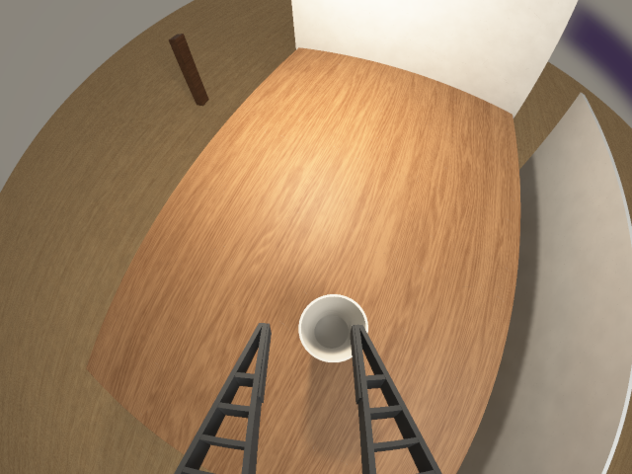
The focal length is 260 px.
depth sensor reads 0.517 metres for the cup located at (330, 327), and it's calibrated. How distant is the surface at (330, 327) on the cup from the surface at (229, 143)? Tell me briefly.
0.584 metres
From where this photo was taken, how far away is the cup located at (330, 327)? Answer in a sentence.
It's 0.517 metres, as stated.
